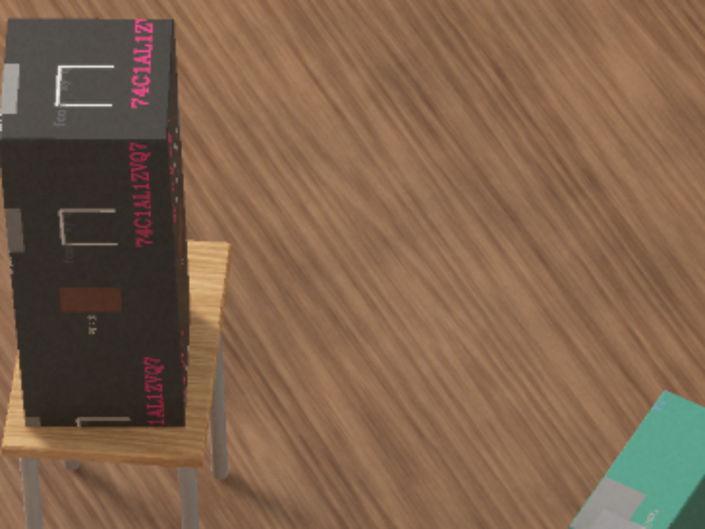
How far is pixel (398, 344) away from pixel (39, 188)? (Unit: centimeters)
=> 41 centimetres.
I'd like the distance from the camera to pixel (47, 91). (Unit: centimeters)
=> 240 centimetres.
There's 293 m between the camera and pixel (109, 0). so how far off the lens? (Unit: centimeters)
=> 293 m can't be right. It looks like about 293 centimetres.
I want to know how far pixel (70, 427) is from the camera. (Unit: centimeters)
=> 253 centimetres.
